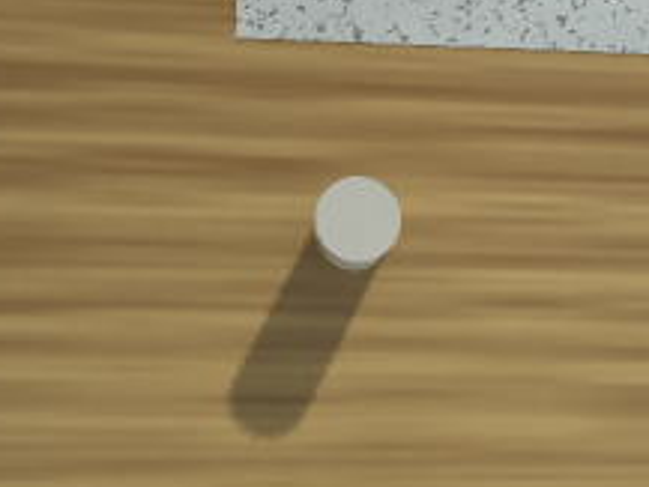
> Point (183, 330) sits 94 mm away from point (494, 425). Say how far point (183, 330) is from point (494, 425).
It comes to 94 mm.
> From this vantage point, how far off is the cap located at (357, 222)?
It's 255 mm away.
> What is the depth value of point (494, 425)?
287 mm from the camera.
